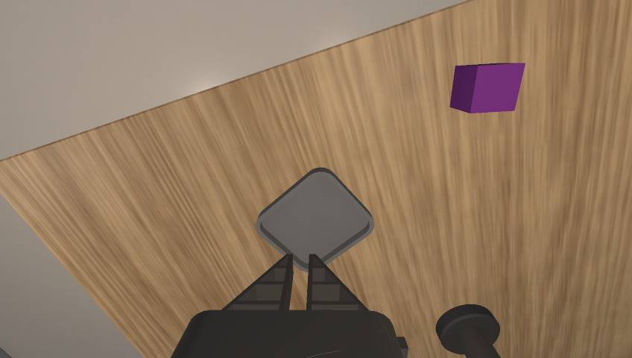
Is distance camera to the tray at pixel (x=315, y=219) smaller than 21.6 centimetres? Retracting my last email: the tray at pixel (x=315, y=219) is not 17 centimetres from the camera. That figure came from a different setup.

no

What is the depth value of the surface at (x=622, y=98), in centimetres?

~28.4 centimetres

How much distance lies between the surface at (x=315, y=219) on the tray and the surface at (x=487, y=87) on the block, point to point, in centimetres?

~22.9 centimetres

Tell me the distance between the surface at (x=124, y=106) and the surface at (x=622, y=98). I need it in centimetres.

~125.7 centimetres

